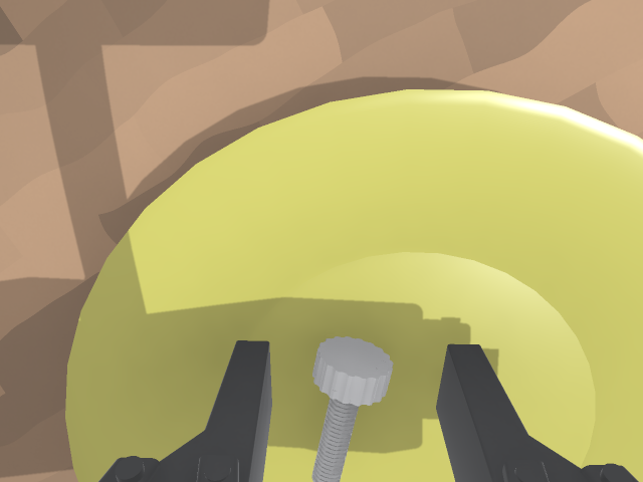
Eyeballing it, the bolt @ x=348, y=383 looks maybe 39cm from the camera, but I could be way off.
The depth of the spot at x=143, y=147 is 12.1cm.
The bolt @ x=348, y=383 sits 11cm from the camera.
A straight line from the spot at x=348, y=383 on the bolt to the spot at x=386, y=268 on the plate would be 3cm long.
